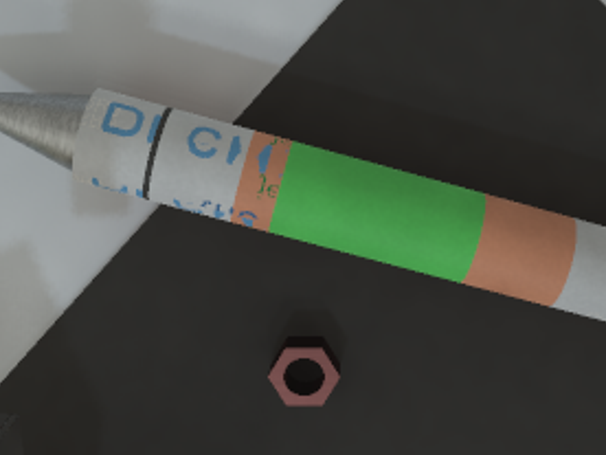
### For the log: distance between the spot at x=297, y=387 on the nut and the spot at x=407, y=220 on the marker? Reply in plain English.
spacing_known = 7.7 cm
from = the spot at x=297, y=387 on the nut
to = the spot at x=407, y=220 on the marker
A straight line from the spot at x=297, y=387 on the nut to the spot at x=407, y=220 on the marker would be 7.7 cm long.

